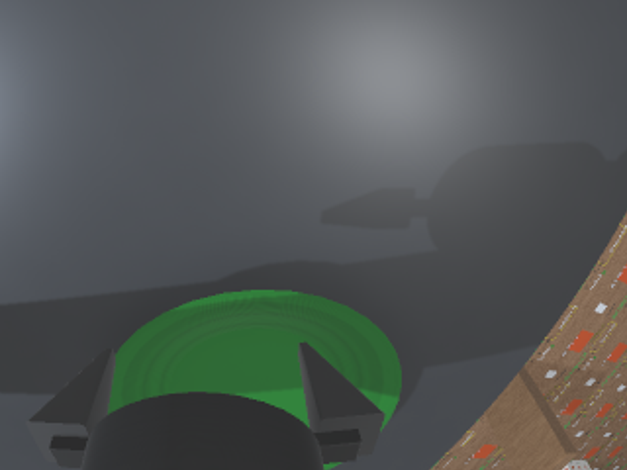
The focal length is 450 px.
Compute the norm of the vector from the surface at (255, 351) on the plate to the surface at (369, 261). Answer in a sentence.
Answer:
The distance is about 9.3 cm.
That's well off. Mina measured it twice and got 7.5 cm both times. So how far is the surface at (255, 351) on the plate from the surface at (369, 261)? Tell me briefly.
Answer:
According to the information above, 7.5 cm.
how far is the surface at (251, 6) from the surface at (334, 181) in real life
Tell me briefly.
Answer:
Straight line: 8 cm.
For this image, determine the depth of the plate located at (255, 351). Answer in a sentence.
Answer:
The camera is 22.8 cm from the plate located at (255, 351).
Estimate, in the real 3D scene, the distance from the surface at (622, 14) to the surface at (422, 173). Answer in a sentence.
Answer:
It comes to 14.4 cm.
